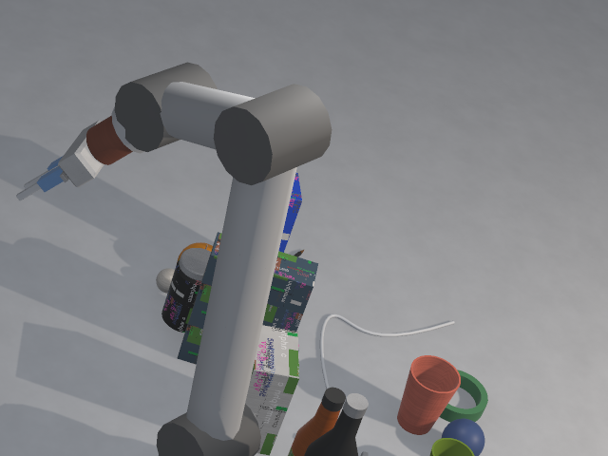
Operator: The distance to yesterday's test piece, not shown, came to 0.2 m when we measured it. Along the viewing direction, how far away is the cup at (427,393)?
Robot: 2.66 m
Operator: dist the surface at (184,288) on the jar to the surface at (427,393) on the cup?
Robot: 0.4 m
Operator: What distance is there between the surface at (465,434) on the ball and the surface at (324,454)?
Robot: 0.39 m
